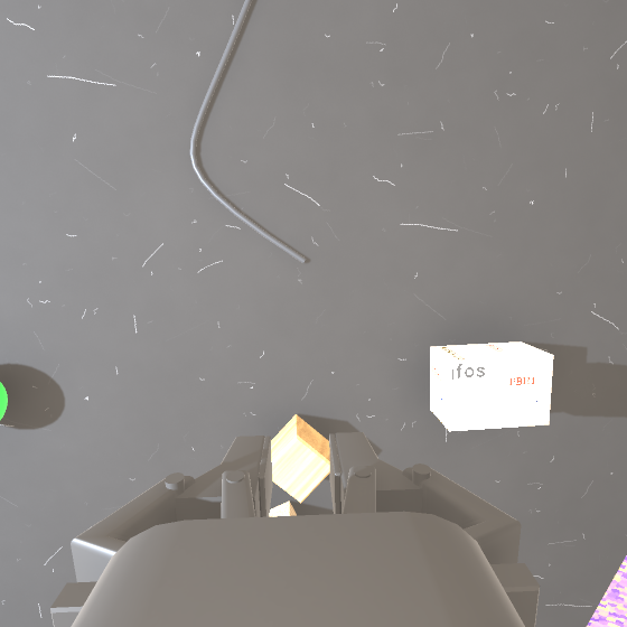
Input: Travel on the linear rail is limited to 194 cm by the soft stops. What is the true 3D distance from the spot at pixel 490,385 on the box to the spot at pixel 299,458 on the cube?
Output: I'd say 12.3 cm.
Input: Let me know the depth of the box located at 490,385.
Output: Estimated at 23.3 cm.
